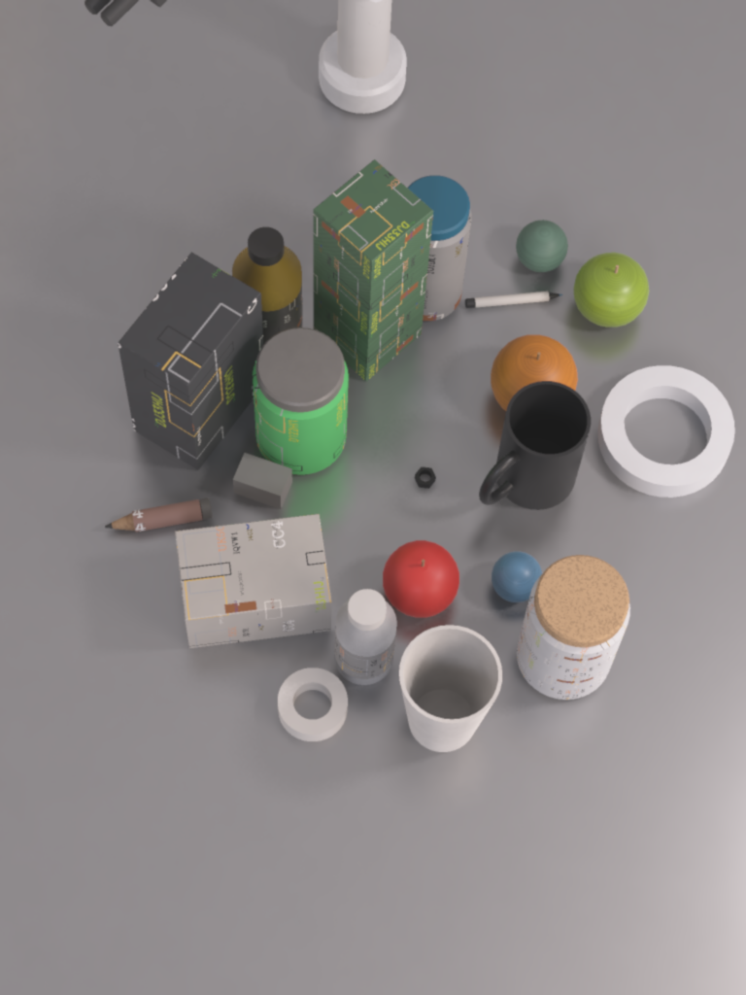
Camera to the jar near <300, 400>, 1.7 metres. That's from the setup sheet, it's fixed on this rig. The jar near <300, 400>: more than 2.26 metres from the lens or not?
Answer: Nope
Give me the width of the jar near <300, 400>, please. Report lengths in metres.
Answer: 0.08 metres
